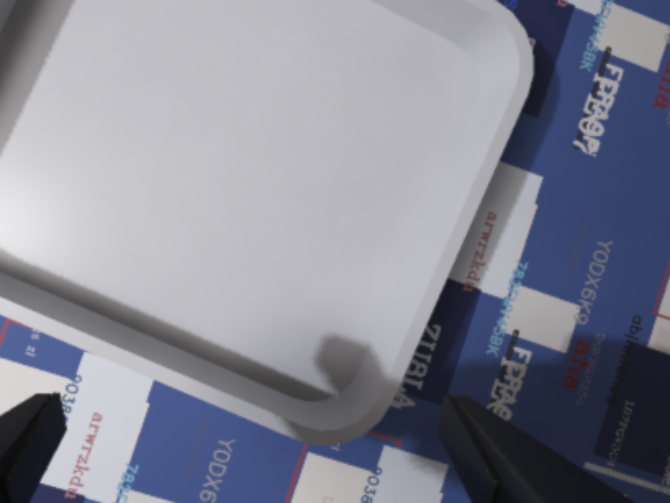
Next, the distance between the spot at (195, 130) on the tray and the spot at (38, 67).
About 8.5 cm.
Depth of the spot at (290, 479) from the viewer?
About 23.6 cm.
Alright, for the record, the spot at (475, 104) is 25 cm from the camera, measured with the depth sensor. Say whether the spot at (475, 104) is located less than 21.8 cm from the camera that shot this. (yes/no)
No.
